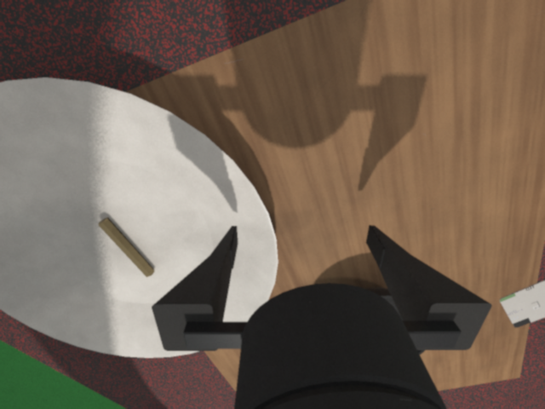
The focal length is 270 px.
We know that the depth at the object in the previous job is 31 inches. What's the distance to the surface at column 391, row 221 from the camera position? 8.4 inches.
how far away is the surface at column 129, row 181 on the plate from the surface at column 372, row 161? 6.8 inches.
